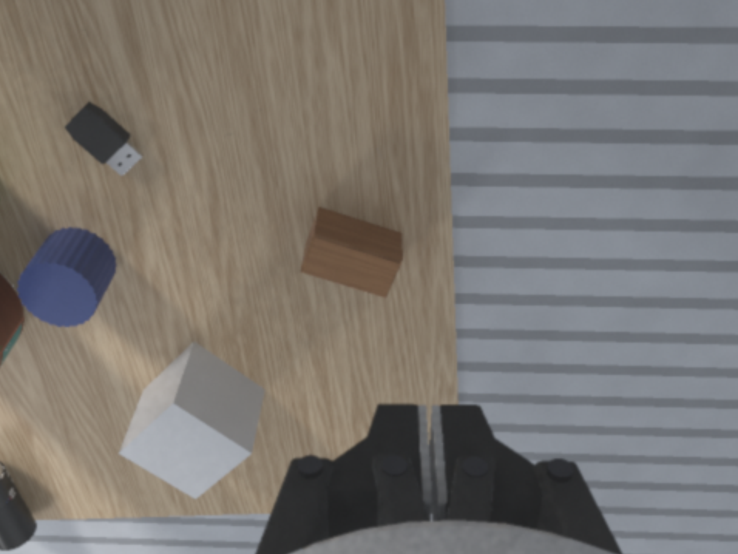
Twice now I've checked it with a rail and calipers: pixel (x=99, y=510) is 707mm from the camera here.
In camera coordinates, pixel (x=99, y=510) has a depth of 707mm.
